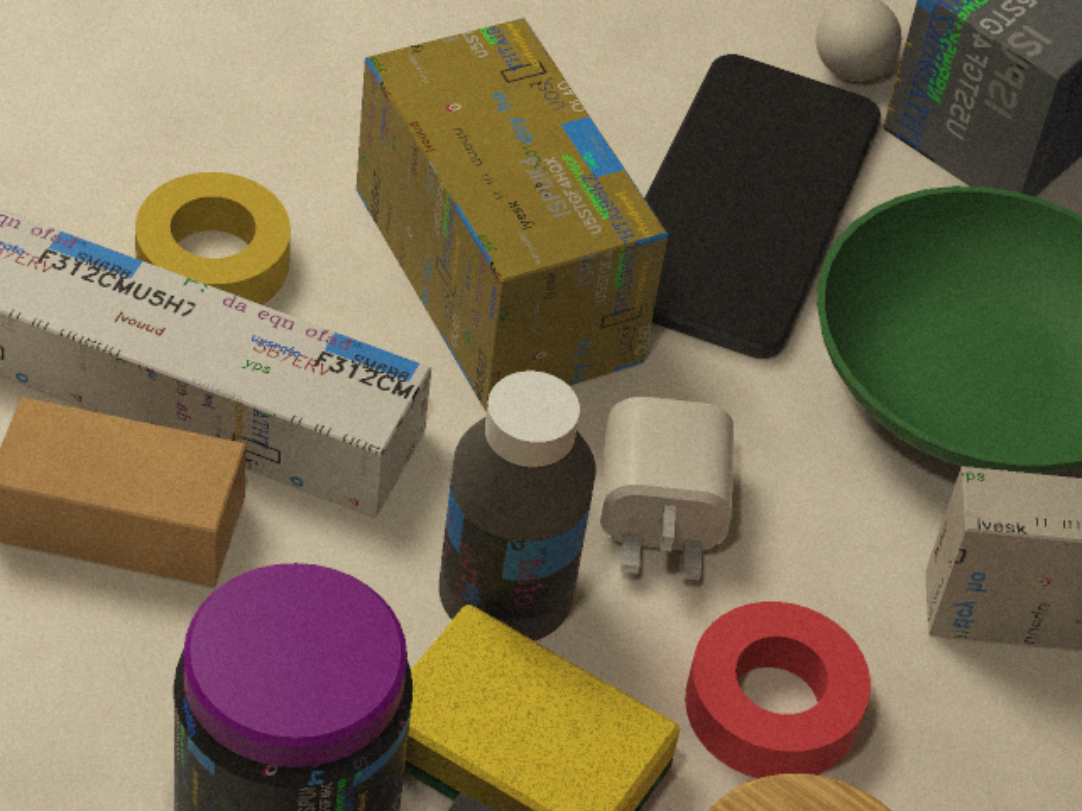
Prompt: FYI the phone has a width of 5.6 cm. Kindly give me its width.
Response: 5.6 cm

